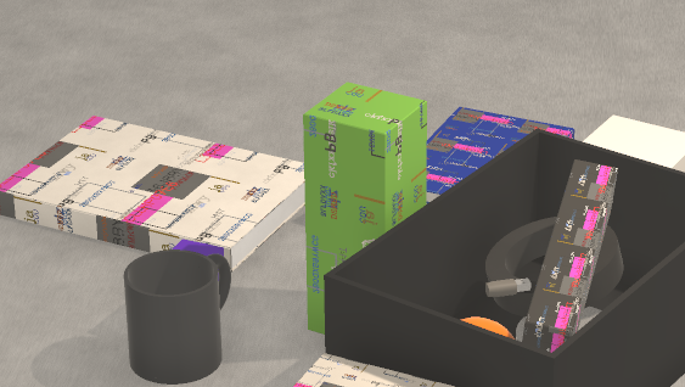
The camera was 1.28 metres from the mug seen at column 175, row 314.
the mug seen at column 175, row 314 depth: 1.28 metres
